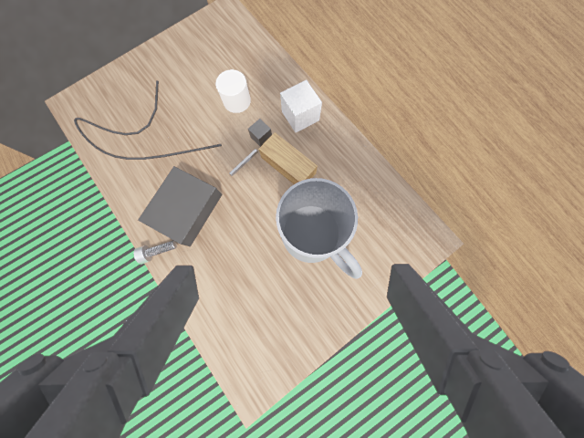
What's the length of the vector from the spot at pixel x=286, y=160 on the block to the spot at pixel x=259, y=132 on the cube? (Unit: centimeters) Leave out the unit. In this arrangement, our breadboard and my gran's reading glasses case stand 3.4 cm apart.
5.9
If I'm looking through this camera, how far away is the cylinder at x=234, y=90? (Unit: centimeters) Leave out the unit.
35.3
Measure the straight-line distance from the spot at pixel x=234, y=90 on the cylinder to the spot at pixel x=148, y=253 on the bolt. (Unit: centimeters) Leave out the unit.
25.2
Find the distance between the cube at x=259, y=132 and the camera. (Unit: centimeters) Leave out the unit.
35.6
